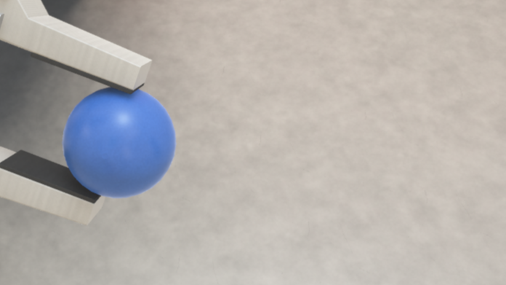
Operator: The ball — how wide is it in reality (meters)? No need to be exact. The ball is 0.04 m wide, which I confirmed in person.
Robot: 0.04 m
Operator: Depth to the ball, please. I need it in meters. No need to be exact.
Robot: approx. 0.22 m
